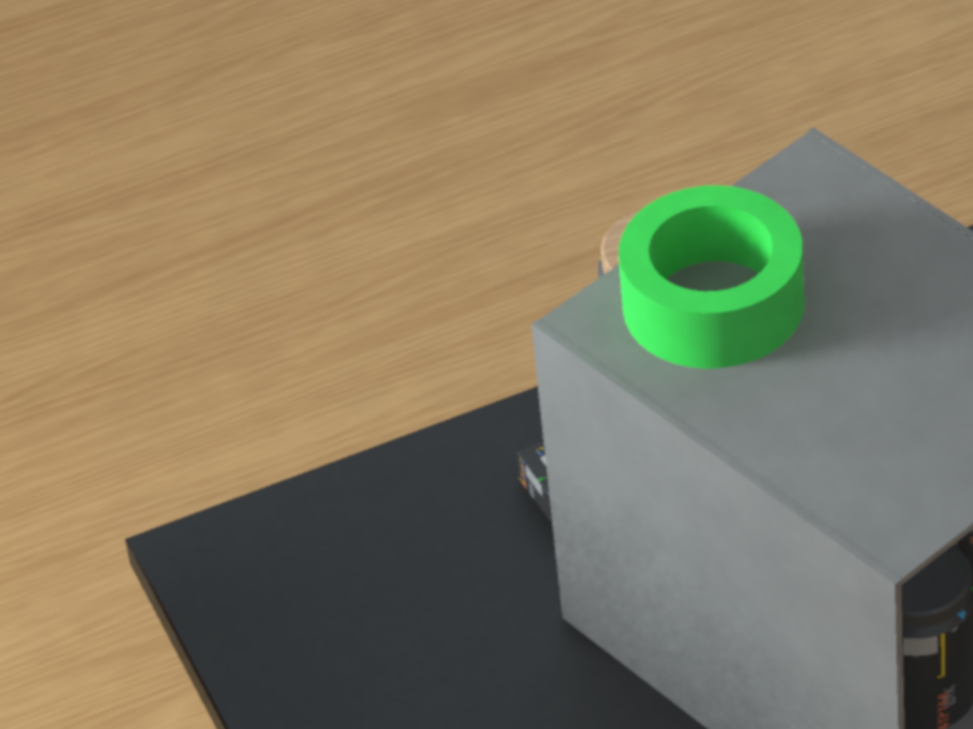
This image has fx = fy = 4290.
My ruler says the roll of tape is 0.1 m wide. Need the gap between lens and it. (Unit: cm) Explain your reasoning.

Actual size ≈ 10.0 cm (as stated)
Endpoints: (621, 276), (803, 276)
Apparent size = 803 − 621 = 182 px
Depth = focal length × actual size ÷ apparent size = 4290 × 10.0 ÷ 182 = 235.7 cm
